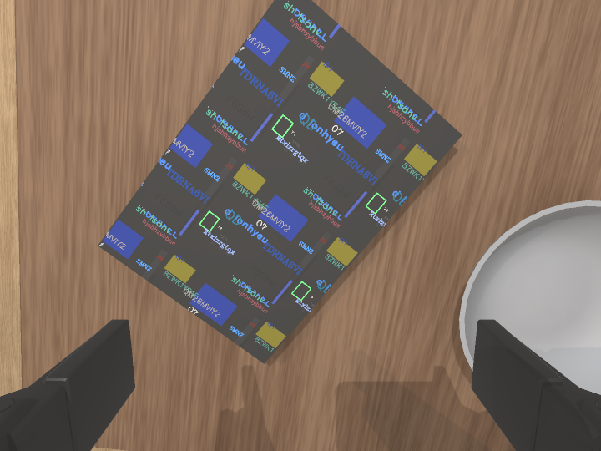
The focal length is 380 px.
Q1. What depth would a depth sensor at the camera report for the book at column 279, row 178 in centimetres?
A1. 21.2 centimetres.

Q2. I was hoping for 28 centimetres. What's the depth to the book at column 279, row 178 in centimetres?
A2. 21.2 centimetres.

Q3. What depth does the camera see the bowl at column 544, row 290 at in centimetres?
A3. 23.9 centimetres.

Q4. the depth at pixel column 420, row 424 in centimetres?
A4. 26.3 centimetres.

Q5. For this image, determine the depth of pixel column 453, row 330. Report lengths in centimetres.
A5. 24.9 centimetres.

